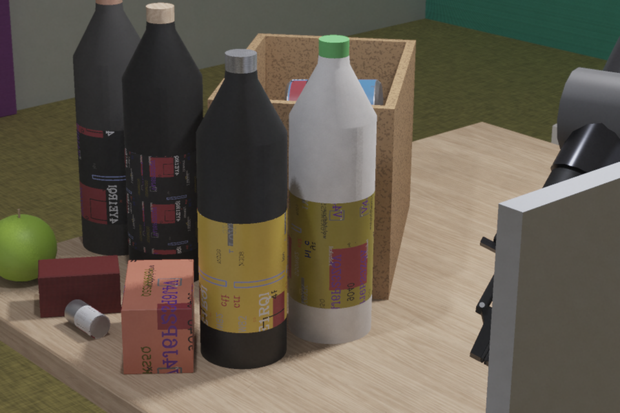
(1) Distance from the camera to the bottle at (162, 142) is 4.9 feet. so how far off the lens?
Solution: Depth: 4.9 feet.
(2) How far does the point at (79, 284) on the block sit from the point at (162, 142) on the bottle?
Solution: Straight line: 0.6 feet.
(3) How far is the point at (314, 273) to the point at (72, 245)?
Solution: I get 1.3 feet.
